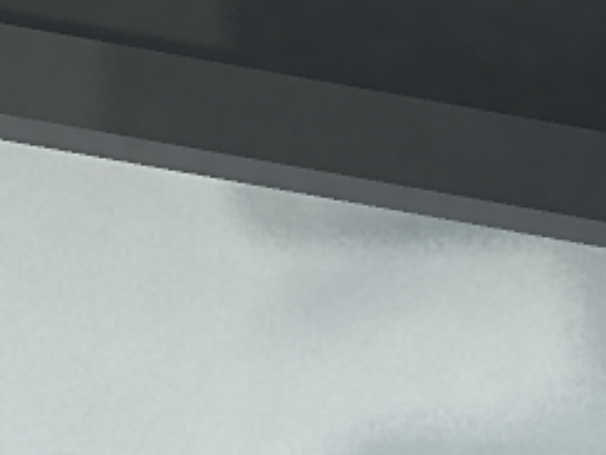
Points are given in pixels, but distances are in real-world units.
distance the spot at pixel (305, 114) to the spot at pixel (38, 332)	5 centimeters
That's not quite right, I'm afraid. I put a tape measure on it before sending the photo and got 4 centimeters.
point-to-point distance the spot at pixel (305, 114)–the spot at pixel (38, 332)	4 centimeters
